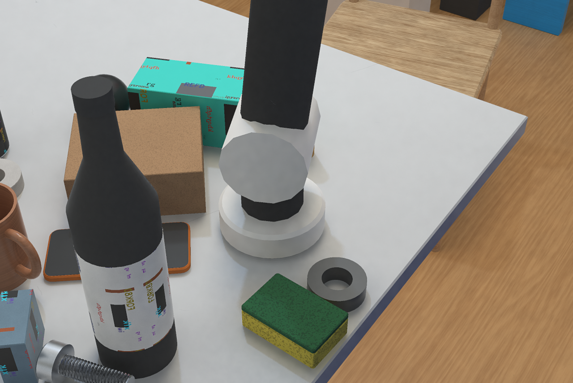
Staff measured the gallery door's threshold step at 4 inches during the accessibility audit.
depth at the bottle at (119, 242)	26 inches.
